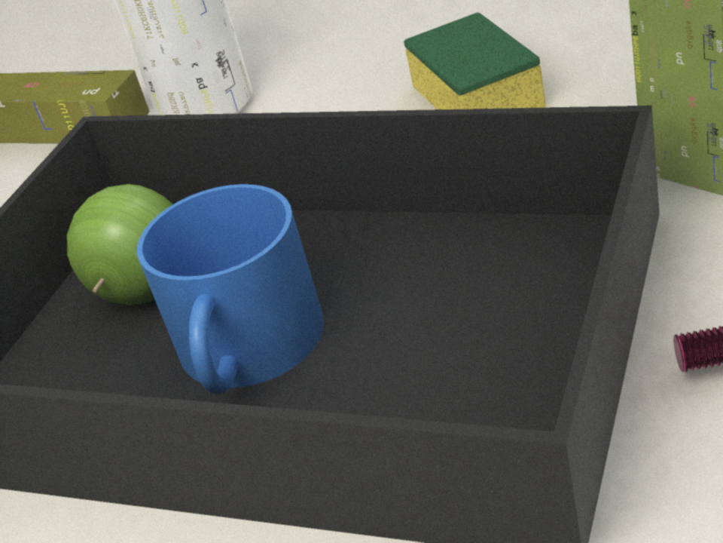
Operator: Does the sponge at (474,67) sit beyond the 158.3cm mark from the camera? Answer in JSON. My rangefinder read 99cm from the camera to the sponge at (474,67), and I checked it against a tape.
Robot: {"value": false}
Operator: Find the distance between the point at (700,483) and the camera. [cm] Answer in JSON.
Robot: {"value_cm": 65.2}
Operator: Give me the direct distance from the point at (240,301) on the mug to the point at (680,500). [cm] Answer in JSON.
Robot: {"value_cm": 29.8}
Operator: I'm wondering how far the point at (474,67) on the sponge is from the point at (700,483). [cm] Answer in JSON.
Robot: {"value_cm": 45.6}
